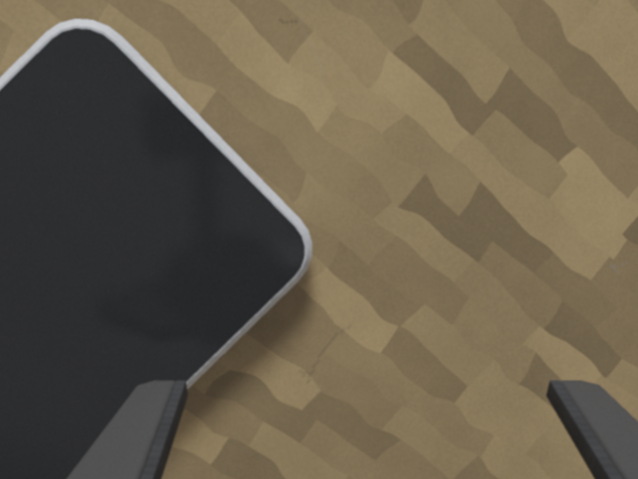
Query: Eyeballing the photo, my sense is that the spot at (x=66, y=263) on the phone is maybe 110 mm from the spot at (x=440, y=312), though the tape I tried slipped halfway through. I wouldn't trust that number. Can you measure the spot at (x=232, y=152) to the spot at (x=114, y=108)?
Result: approx. 25 mm
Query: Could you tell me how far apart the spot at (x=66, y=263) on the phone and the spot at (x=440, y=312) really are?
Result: approx. 92 mm
